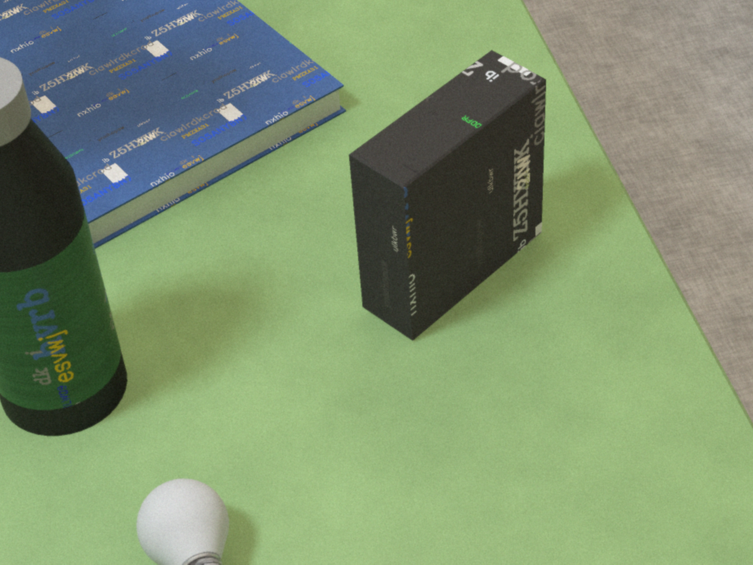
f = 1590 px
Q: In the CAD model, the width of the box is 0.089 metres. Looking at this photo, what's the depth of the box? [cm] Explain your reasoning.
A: True size ≈ 8.9 cm (from the question)
Endpoints: (359, 266), (544, 109)
Apparent size = sqrt((544 - 359)^2 + (266 - 109)^2) = 243 px
Distance = focal length * true size / apparent size = 1590 * 8.9 / 243 = 58.2 cm
